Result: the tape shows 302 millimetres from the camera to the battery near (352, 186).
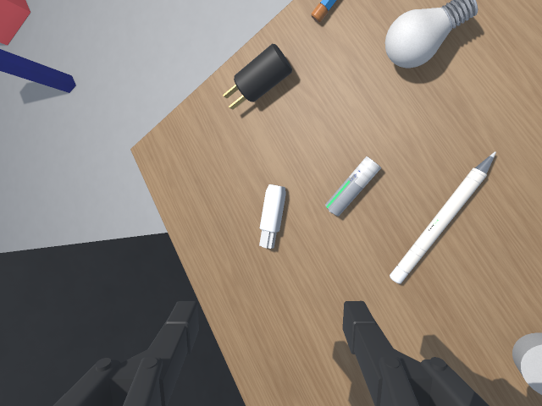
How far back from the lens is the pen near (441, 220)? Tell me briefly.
The depth is 276 millimetres.
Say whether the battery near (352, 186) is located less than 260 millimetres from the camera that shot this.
No.
